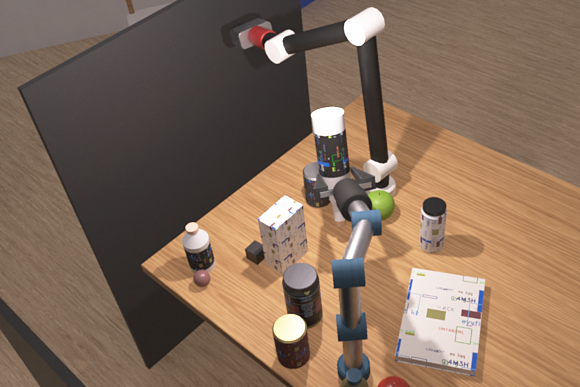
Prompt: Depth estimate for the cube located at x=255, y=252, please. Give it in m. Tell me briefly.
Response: Its depth is about 1.66 meters.

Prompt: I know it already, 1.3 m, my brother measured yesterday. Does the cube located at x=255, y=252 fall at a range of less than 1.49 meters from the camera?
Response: Yes.

